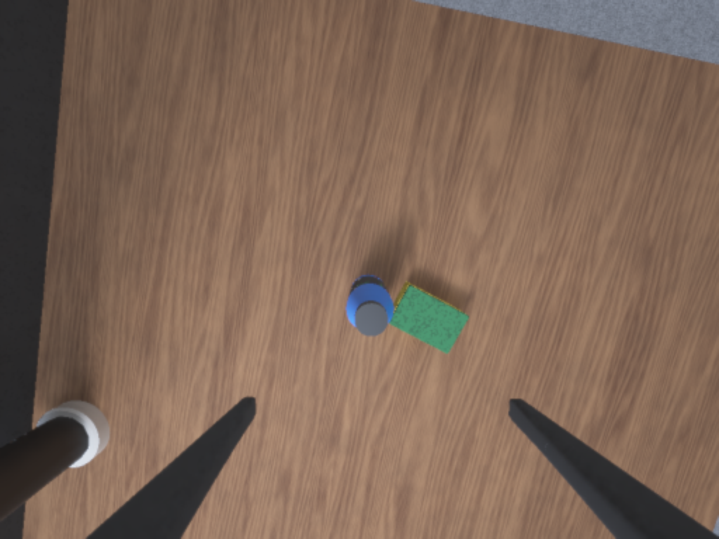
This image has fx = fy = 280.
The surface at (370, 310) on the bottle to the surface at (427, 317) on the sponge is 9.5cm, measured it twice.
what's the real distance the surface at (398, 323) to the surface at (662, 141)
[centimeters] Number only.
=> 30.3
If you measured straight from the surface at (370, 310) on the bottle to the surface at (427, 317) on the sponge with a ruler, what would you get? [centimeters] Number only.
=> 9.5
